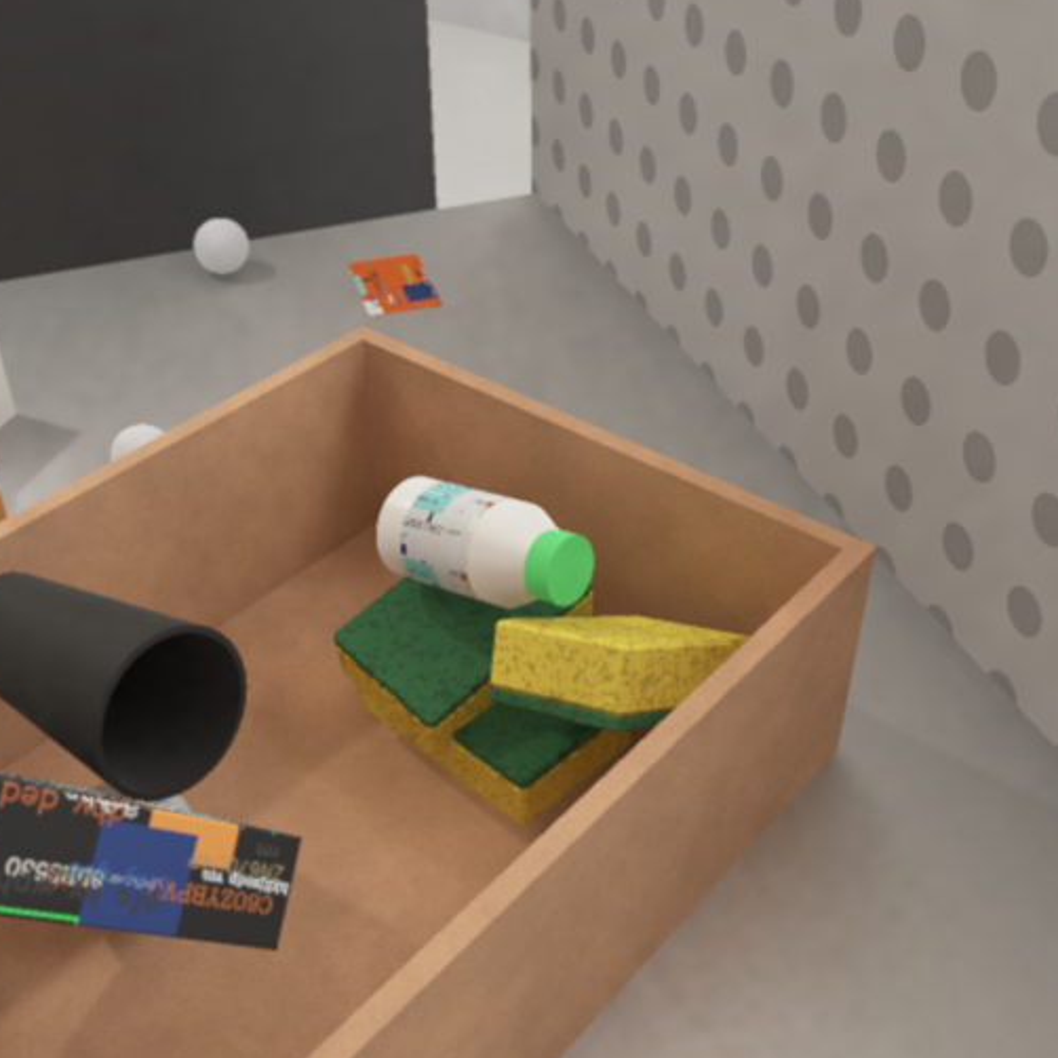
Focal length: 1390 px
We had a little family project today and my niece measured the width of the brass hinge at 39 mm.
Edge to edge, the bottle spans 44 mm.
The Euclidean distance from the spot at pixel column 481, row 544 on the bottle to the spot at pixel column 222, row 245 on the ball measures 532 mm.
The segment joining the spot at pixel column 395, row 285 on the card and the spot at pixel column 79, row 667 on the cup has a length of 577 mm.
